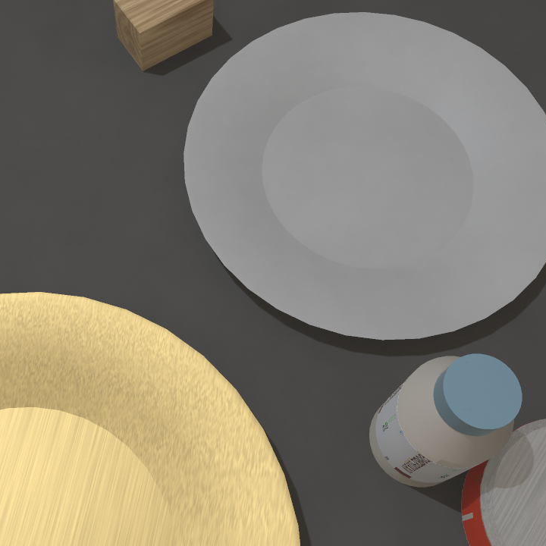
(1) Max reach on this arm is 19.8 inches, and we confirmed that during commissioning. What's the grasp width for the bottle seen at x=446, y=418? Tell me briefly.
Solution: roughly 1.8 inches
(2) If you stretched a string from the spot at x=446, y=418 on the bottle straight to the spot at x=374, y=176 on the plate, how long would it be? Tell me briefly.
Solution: Just about 7 inches.
